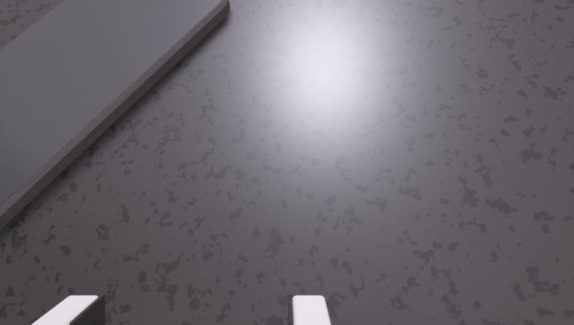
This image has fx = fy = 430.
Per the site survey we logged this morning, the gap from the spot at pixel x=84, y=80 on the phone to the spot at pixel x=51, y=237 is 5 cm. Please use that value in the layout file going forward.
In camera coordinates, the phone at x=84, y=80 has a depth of 14 cm.
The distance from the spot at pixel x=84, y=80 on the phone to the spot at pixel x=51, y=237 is 5 cm.
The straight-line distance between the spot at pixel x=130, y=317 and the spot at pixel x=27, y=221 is 4 cm.
